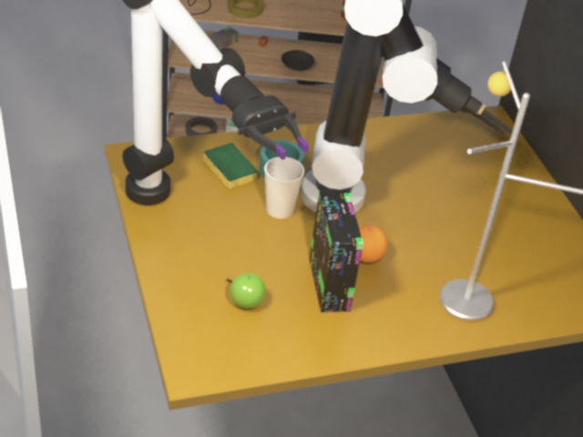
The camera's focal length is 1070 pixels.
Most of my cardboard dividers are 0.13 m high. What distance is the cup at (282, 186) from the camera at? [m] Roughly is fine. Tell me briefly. It's about 2.2 m away.
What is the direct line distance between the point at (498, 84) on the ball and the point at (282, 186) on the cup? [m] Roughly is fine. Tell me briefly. My estimate is 0.5 m.
